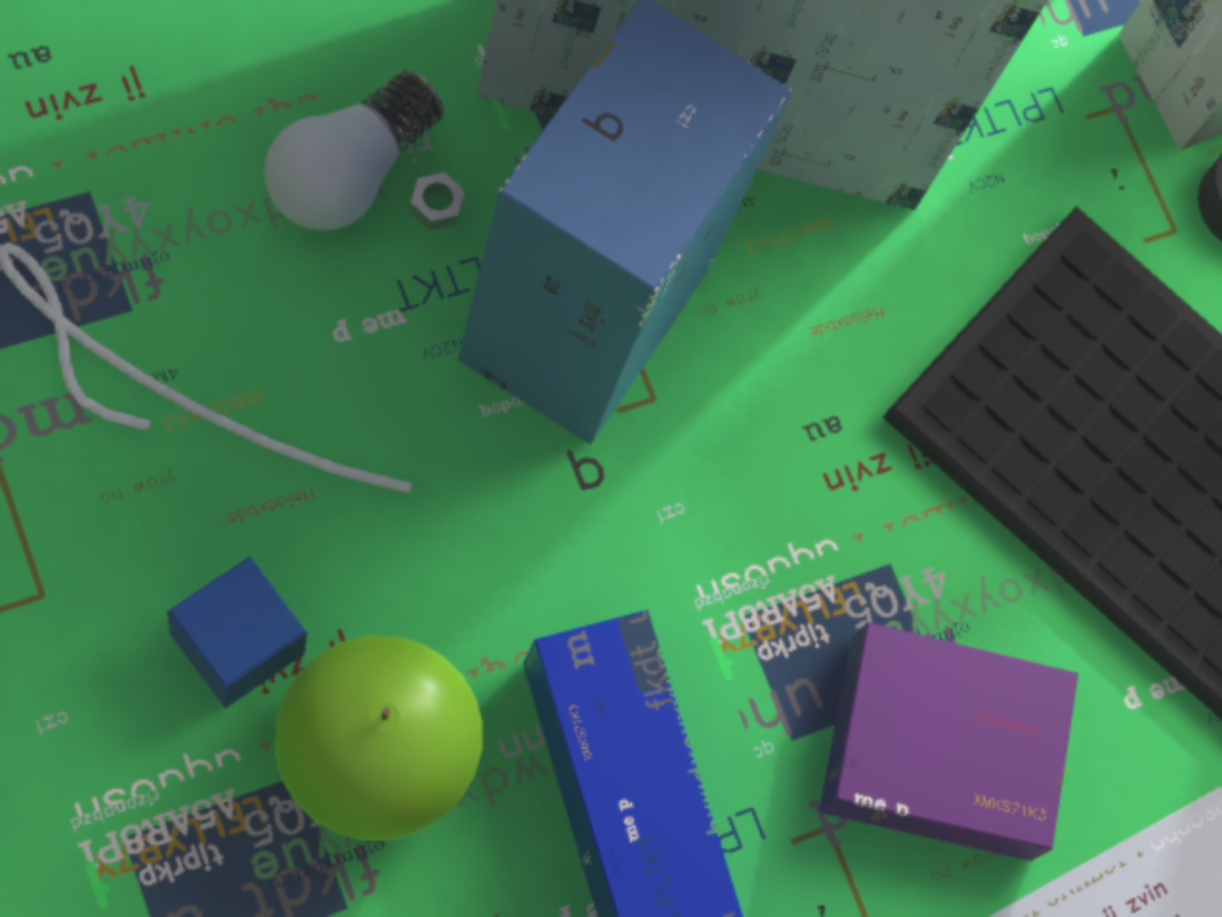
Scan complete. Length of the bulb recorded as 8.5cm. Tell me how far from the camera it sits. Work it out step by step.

Physical size = 8.5 cm, as given
Edges: (271, 198), (444, 112)
Size in pixels = sqrt((444 - 271)^2 + (198 - 112)^2) = 193 px
Focal length ≈ 2440 px
Depth = focal length * physical size / size in pixels = 2440 * 8.5 / 193 = 107.5 cm
